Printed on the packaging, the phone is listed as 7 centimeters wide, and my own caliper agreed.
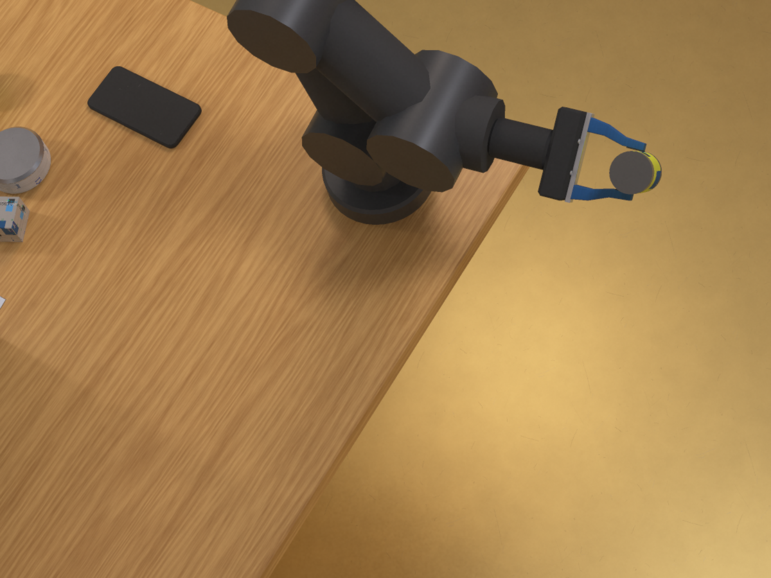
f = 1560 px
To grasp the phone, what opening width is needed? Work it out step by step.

Real size = 7.0 cm (your figure)
Answer: 7.0 cm
